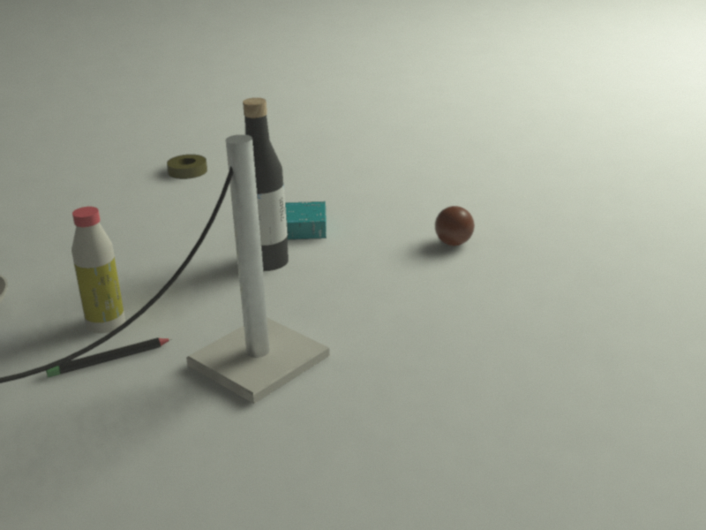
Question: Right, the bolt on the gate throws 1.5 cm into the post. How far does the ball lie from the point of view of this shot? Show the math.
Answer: True span: about 5.5 cm
Opposite edges: (434, 225), (474, 225)
Span in the image = 474 - 434 = 40 px
Focal length: about 900 px
Distance = focal length * true span / span in the image = 900 * 5.5 / 40 = 123.8 cm
